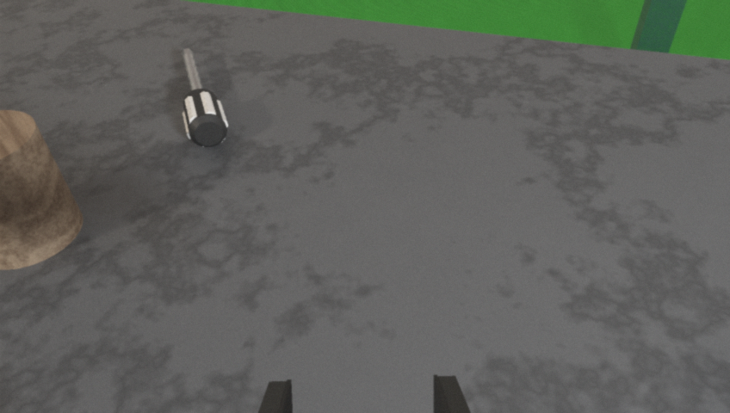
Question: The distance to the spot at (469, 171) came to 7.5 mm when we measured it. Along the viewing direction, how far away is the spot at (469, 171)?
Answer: I think there's been a mix-up: it looks like 313 mm, not 7.5 mm.

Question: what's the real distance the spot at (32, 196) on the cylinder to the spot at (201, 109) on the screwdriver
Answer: 110 mm

